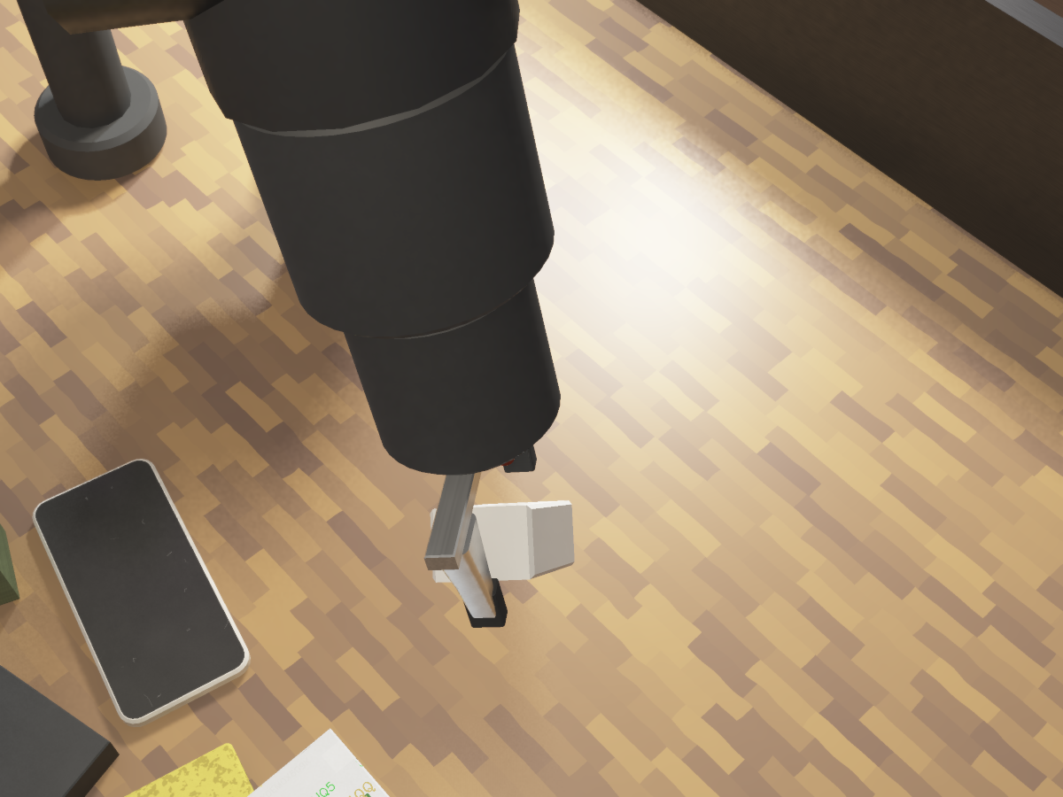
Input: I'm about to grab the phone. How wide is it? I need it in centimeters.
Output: 7
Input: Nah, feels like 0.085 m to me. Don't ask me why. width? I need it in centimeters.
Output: 7
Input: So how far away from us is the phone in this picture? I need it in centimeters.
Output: 72.8
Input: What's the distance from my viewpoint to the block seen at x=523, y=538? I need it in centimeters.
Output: 41.7
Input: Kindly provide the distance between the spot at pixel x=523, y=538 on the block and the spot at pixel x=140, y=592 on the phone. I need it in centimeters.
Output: 37.8
